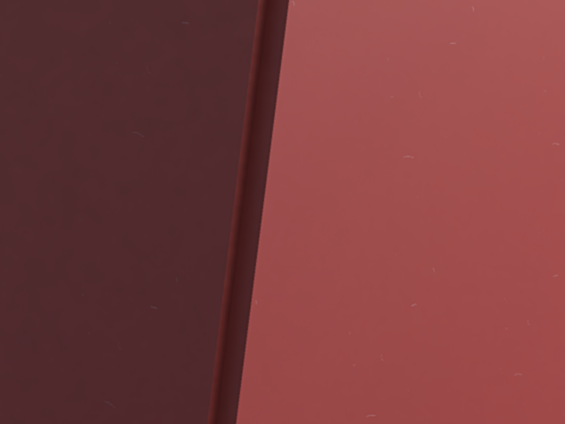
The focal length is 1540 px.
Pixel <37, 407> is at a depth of 43.2 centimeters.
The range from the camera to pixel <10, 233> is 43.4 centimeters.
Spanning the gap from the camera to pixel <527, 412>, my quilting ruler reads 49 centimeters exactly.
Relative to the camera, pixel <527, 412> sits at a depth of 49 centimeters.
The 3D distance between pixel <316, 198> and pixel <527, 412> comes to 14.3 centimeters.
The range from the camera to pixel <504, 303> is 46.4 centimeters.
